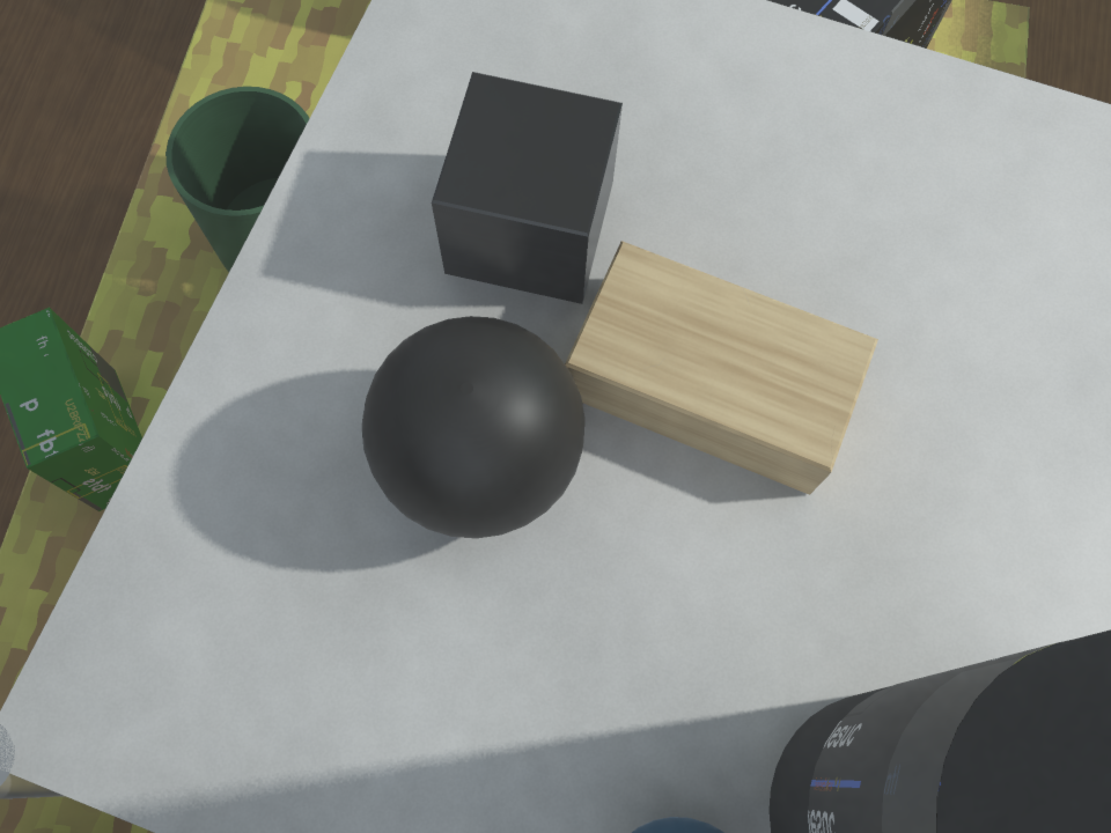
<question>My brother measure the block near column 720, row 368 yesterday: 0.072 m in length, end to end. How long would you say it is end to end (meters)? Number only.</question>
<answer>0.072</answer>
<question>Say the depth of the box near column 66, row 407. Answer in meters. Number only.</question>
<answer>0.484</answer>
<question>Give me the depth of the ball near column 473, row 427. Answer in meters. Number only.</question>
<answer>0.231</answer>
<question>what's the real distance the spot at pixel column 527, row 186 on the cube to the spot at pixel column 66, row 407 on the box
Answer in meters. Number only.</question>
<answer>0.314</answer>
